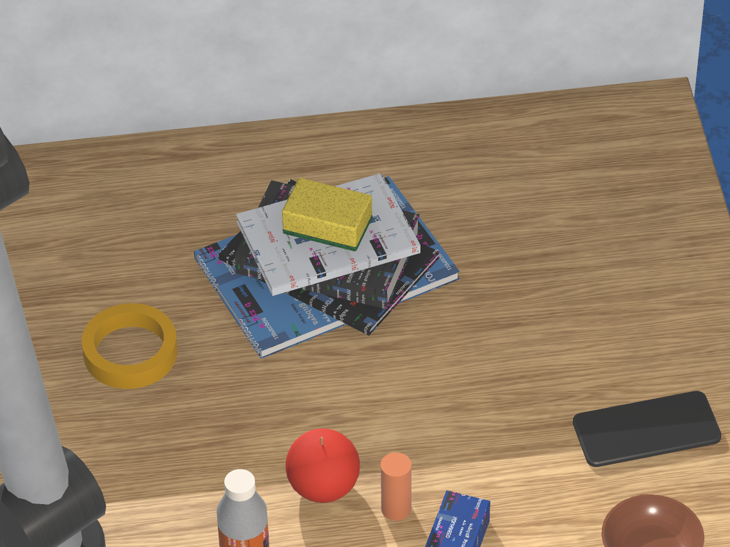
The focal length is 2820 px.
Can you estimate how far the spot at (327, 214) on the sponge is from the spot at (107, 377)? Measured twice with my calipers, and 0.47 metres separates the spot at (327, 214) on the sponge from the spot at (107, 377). 0.47 metres.
